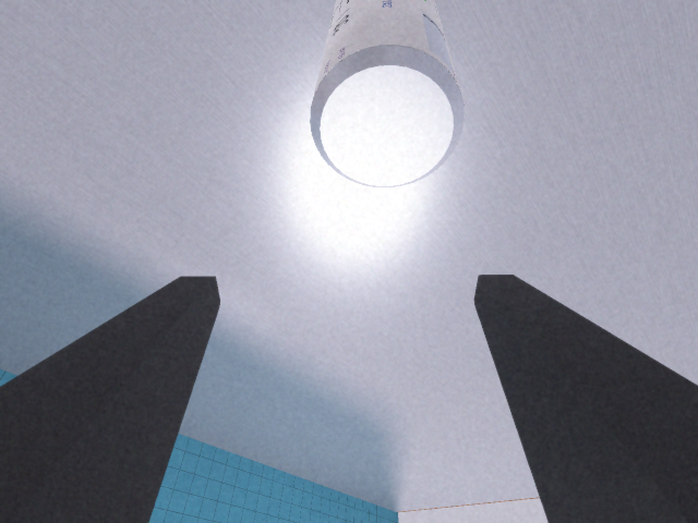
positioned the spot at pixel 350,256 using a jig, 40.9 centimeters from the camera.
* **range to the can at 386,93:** 13.7 centimeters
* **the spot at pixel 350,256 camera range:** 40.9 centimeters
